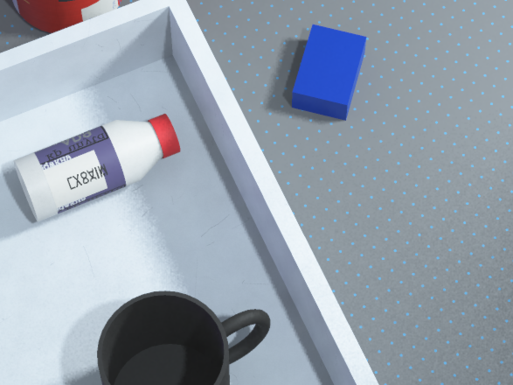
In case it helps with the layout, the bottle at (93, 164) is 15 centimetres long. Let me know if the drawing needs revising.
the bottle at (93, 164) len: 15 centimetres.
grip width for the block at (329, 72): 6 centimetres.
